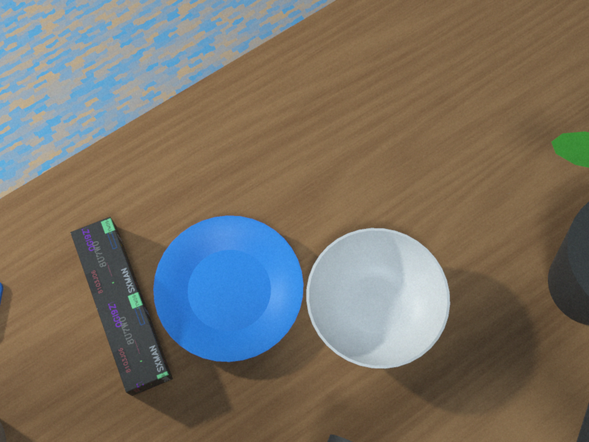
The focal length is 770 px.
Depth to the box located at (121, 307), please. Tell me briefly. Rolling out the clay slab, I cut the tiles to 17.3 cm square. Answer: Depth: 87.3 cm.
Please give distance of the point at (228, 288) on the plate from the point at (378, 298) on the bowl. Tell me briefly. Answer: About 17.9 cm apart.
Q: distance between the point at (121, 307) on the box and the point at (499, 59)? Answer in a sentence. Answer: It's about 58.6 cm.
